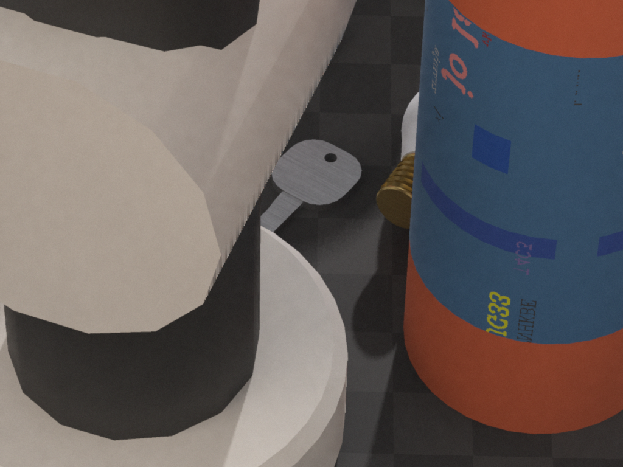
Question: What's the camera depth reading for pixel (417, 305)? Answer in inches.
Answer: The camera sees pixel (417, 305) at a depth of 31.9 in.

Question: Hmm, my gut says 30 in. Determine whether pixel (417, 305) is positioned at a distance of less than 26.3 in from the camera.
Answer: no

